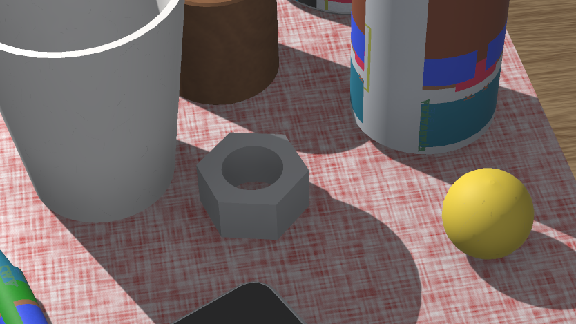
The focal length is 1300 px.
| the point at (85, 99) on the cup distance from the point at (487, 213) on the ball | 15.1 centimeters |
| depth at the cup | 45.9 centimeters |
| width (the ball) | 3.3 centimeters |
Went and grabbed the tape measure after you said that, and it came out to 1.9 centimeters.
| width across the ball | 1.9 centimeters |
